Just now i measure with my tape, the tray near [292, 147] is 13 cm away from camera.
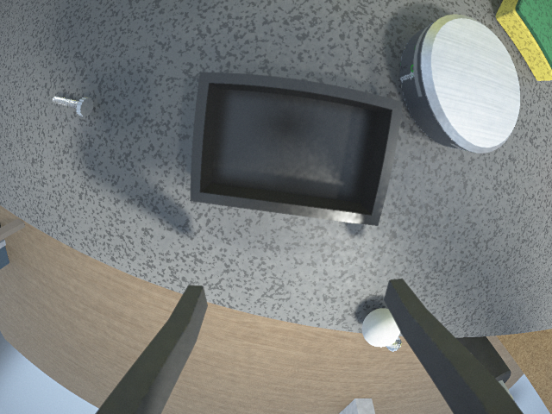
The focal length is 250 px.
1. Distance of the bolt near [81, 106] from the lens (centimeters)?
11.5
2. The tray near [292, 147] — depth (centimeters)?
13
